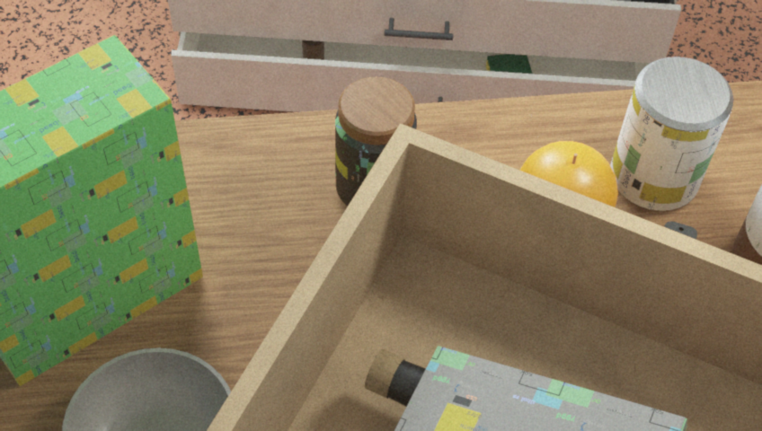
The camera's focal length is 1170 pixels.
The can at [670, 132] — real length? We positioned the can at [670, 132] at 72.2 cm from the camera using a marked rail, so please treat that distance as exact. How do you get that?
Distance from the camera = 72.2 cm (as stated)
Endpoints: (646, 208), (695, 60)
Apparent size = sqrt((695 - 646)^2 + (208 - 60)^2) = 156 px
Actual size = distance from the camera * apparent size / focal length = 72.2 * 156 / 1170 = 9.6 cm
